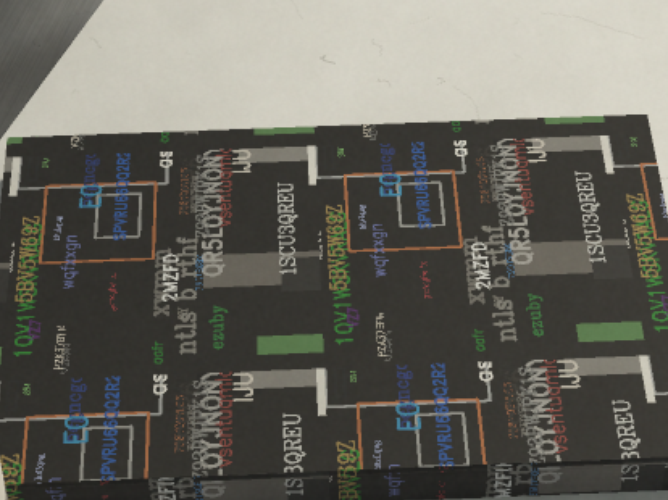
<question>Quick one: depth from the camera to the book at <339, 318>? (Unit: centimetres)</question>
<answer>The camera is 59 cm from the book at <339, 318>.</answer>
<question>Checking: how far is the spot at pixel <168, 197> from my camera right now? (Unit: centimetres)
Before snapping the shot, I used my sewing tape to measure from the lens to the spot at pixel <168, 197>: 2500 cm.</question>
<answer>About 62.4 cm, going by the photo. Is 2500 cm a typo?</answer>
